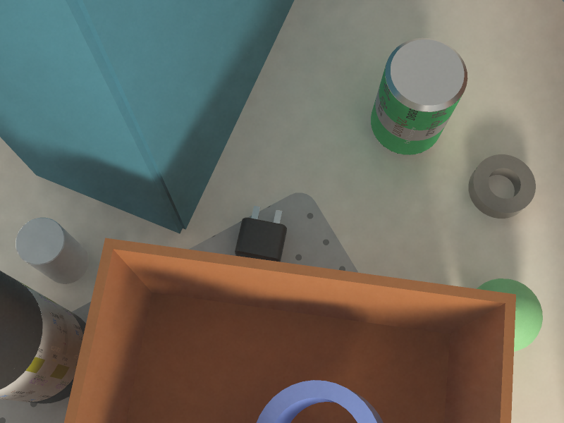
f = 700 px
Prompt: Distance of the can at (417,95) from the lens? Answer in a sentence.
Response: I'd estimate 617 mm.

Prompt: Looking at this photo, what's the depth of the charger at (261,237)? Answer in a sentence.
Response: The camera is 666 mm from the charger at (261,237).

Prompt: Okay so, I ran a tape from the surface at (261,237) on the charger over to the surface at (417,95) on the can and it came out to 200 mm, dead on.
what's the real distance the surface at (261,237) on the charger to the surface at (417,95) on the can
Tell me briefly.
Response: Straight line: 200 mm.

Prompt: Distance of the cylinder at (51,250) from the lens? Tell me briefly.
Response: Depth: 616 mm.

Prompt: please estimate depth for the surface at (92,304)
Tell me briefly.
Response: 510 mm from the camera.

